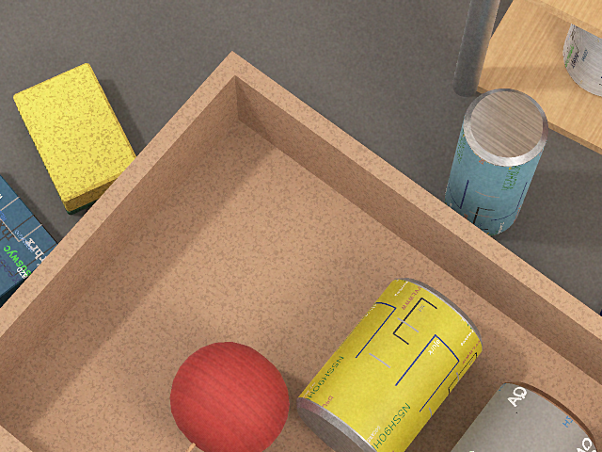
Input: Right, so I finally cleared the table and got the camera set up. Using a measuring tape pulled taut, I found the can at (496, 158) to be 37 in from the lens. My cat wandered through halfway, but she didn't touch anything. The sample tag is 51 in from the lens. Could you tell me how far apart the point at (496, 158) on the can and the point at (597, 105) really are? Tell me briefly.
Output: It comes to 7 in.
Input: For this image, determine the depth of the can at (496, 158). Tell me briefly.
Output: It's 37 in away.
